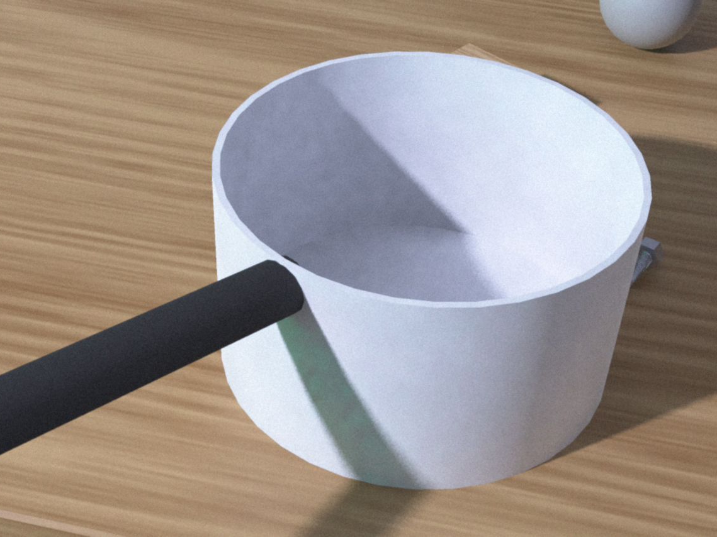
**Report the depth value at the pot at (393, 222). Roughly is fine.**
Roughly 68 centimeters.

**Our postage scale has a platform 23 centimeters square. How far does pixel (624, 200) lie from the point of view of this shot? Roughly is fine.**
The camera is 59 centimeters from pixel (624, 200).

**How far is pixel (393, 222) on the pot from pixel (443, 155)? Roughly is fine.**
About 4 centimeters.

